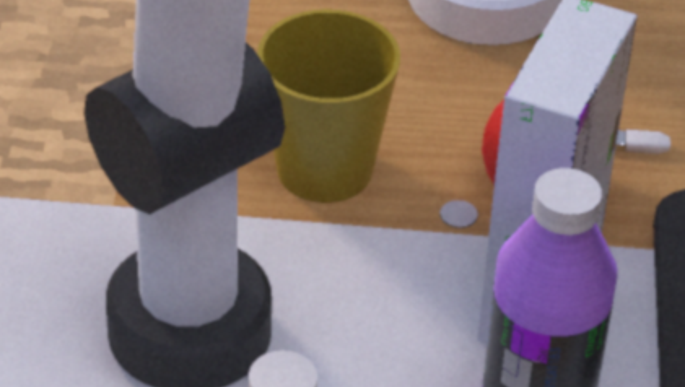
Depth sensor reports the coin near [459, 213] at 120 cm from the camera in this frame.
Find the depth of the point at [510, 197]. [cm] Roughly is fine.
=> Roughly 105 cm
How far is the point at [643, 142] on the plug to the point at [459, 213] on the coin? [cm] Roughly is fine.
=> Roughly 12 cm
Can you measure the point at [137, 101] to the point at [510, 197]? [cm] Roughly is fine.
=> Roughly 19 cm
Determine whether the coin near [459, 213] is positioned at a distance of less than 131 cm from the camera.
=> Yes
